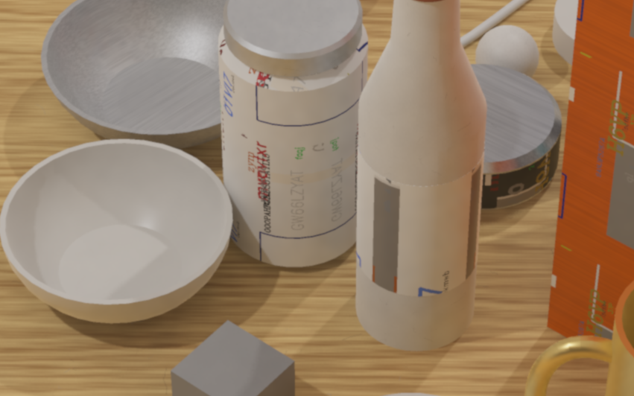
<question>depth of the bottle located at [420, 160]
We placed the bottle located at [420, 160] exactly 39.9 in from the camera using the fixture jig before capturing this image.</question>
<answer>39.9 in.</answer>
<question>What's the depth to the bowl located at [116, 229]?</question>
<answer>45.2 in.</answer>
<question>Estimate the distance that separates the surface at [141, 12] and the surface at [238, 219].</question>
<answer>6.4 in.</answer>
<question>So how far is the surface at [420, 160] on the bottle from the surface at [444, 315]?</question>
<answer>3.9 in.</answer>
